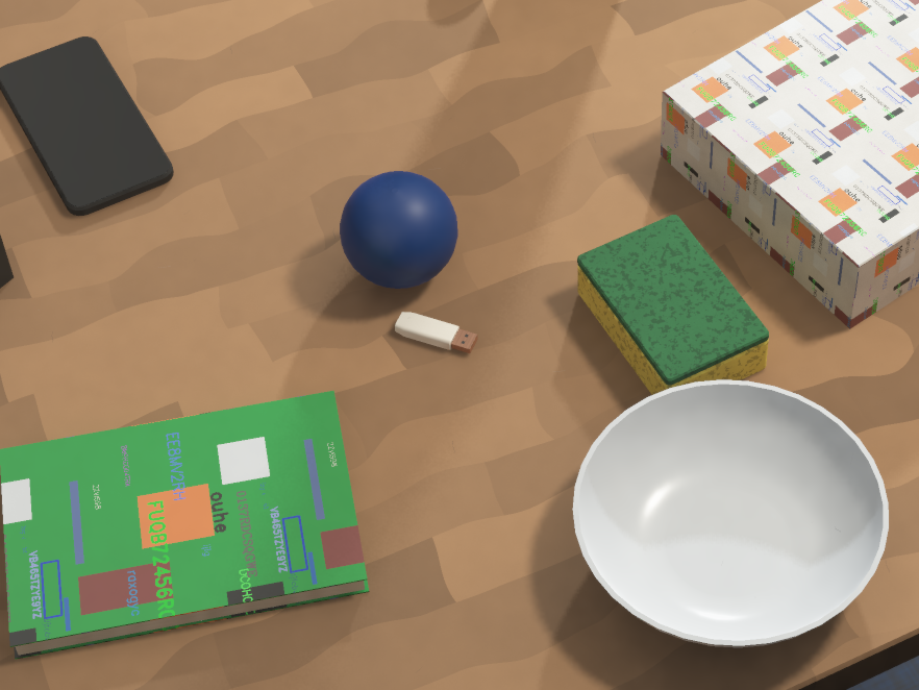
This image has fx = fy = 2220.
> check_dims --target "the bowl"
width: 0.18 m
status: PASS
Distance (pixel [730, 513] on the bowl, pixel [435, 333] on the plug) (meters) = 0.22
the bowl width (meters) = 0.18
